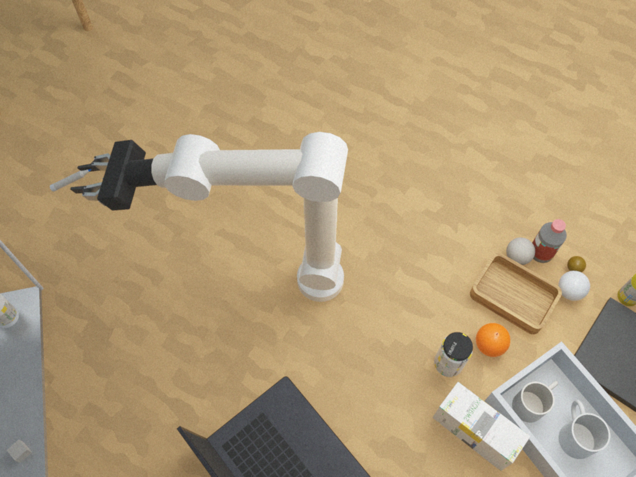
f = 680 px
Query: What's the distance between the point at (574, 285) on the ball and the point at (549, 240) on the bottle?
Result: 0.12m
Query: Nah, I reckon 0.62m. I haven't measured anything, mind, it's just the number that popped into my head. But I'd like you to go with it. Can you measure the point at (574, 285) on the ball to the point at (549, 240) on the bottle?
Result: 0.12m
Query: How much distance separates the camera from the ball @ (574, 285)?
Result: 1.56m
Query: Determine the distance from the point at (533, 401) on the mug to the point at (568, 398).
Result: 0.08m
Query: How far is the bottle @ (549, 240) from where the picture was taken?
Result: 1.57m
